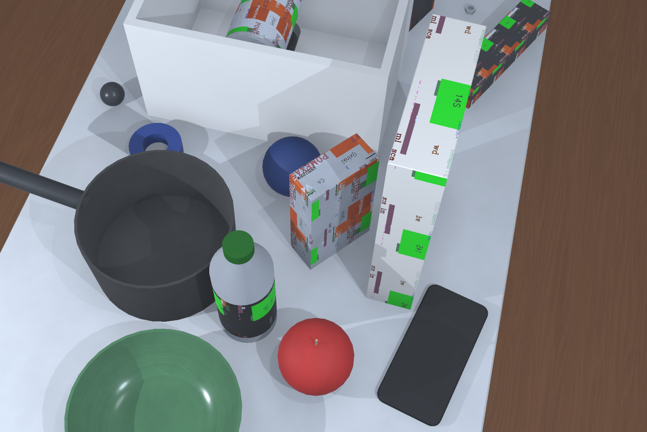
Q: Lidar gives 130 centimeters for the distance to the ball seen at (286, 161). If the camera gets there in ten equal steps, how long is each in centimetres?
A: 13 centimeters.
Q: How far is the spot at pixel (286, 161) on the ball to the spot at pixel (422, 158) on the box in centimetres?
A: Approx. 37.7 centimeters.
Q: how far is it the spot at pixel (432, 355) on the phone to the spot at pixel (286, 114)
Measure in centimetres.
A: Approx. 44.4 centimeters.
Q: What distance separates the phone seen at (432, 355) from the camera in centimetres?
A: Approx. 123.6 centimeters.
